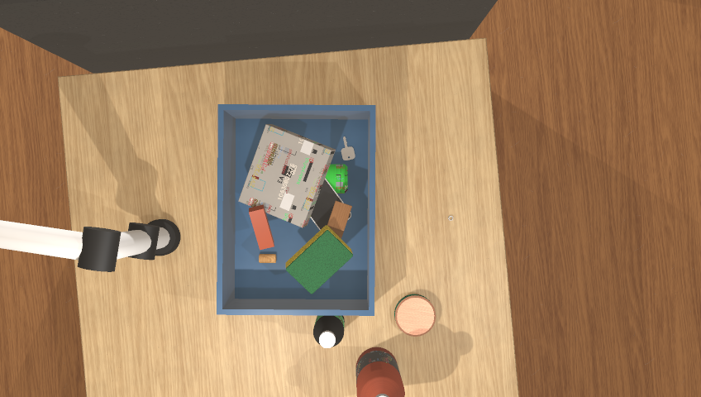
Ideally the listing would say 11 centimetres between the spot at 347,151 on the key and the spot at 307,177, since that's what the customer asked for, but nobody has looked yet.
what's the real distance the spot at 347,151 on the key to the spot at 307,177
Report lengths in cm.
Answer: I'd say 17 centimetres.
